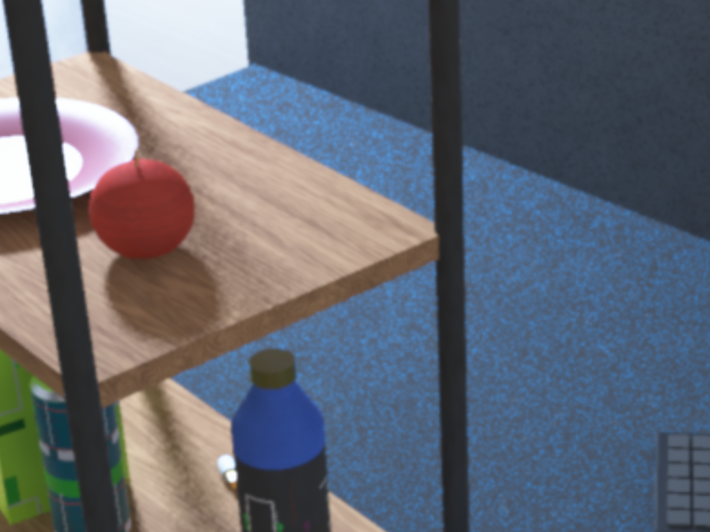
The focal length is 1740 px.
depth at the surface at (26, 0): 802 mm
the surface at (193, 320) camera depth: 970 mm
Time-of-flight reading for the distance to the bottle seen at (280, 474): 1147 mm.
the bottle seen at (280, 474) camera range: 1147 mm
